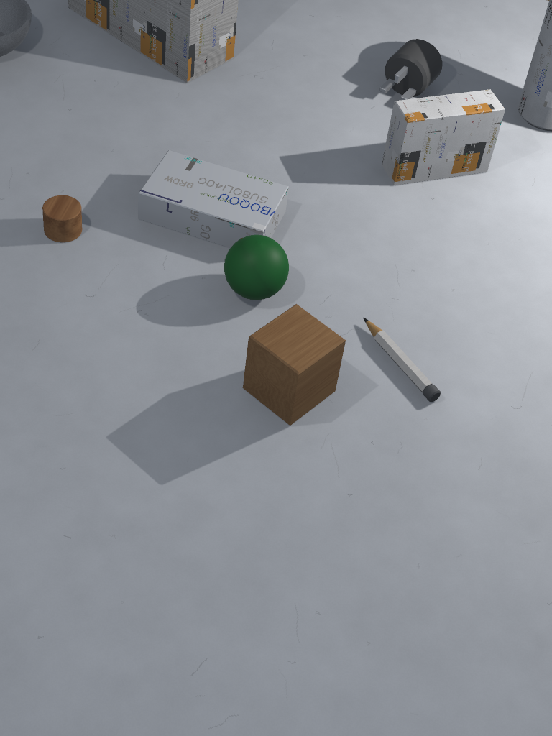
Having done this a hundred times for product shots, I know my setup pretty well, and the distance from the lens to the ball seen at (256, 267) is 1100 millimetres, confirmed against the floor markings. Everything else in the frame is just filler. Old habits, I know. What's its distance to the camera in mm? 1100 mm
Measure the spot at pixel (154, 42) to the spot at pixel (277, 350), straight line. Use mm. 528 mm
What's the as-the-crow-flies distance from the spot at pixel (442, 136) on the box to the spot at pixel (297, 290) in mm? 244 mm
